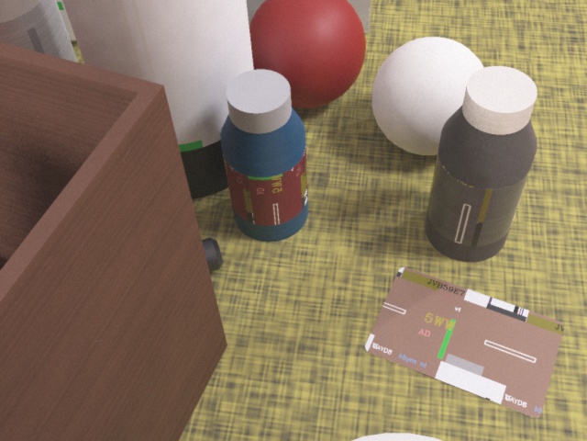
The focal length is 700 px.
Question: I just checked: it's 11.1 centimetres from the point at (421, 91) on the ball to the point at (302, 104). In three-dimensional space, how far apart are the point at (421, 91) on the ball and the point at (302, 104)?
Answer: 11.1 centimetres.

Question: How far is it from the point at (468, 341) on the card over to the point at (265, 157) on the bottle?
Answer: 18.3 centimetres.

